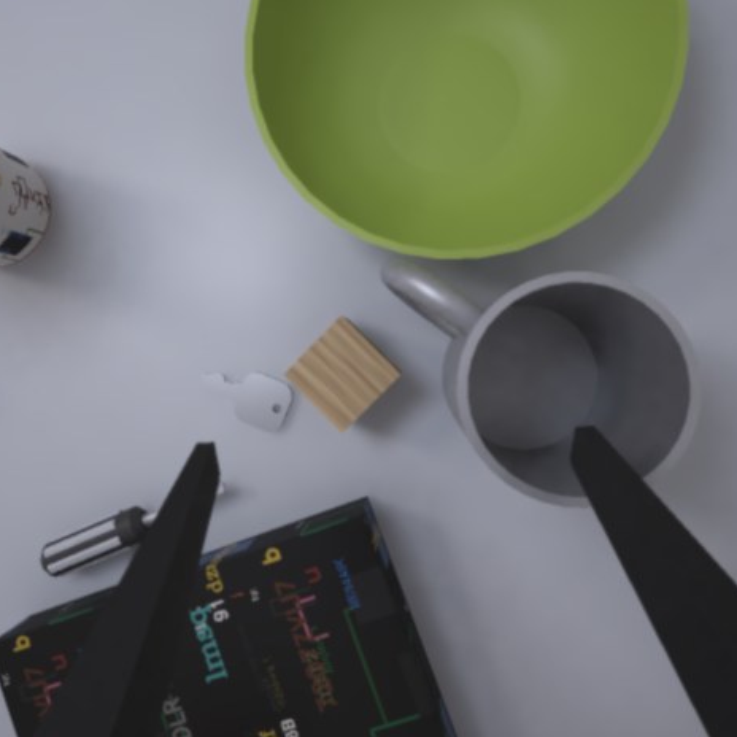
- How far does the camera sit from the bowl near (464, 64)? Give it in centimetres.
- Approximately 23.9 cm
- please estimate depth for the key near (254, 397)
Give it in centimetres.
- Approximately 25.1 cm
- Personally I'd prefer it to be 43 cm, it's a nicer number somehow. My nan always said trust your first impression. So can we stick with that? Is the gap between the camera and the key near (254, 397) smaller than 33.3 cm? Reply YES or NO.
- YES
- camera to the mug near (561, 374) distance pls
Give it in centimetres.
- Approximately 24 cm
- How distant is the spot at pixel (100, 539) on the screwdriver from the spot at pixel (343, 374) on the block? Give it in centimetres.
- Approximately 13 cm
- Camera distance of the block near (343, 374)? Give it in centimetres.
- Approximately 21.9 cm
